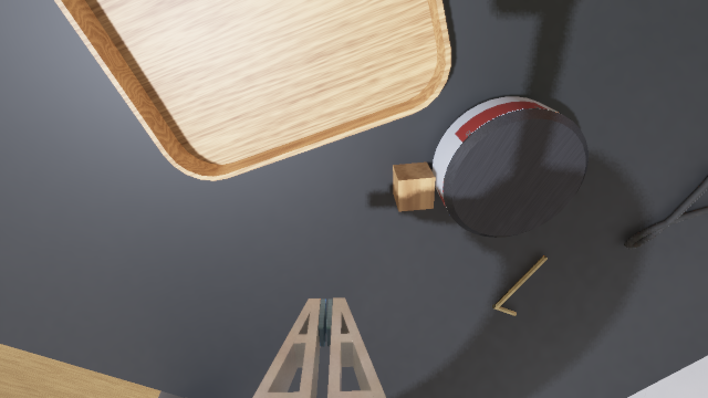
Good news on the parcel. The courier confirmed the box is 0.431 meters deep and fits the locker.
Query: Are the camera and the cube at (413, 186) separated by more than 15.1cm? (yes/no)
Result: Yes.
